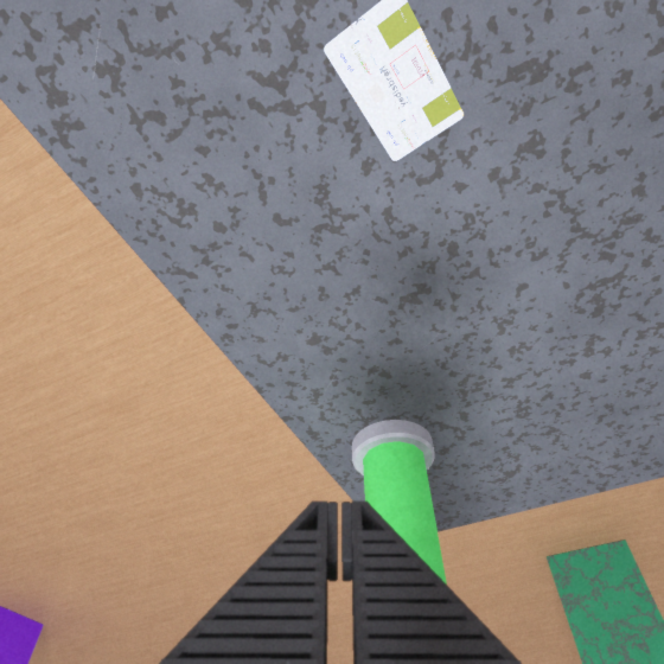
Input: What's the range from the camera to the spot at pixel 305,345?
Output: Somewhere near 45.7 centimeters.
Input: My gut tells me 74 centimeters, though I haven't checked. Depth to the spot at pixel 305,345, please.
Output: It's about 45.7 centimeters away.
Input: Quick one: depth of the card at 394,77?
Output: It's 31.1 centimeters away.
